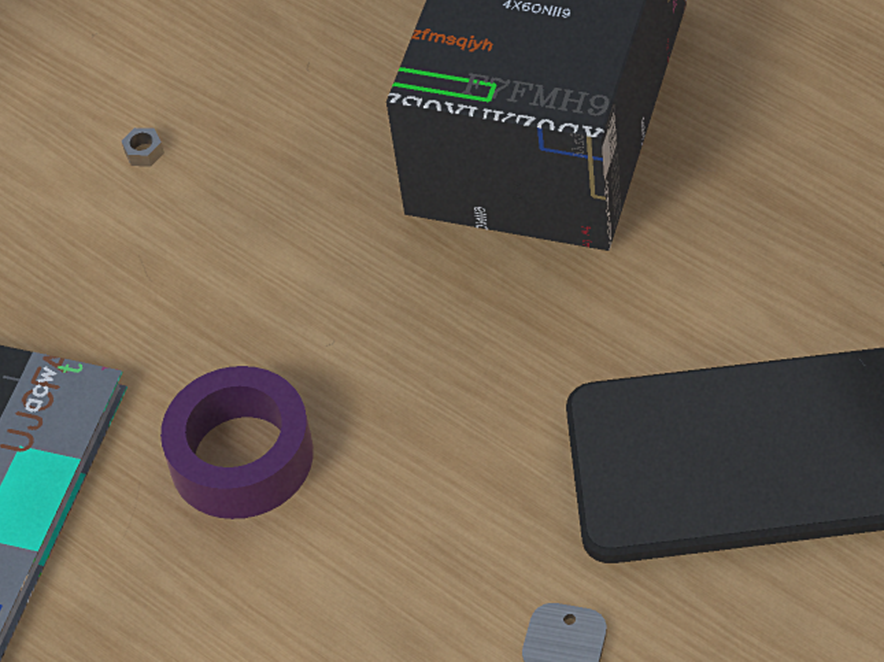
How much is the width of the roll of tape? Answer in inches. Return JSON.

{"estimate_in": 1.9}

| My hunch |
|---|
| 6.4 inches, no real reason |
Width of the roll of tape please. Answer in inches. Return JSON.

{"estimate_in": 1.9}

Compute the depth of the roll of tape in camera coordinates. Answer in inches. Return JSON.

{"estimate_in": 34.9}

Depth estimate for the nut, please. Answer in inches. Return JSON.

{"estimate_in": 39.3}

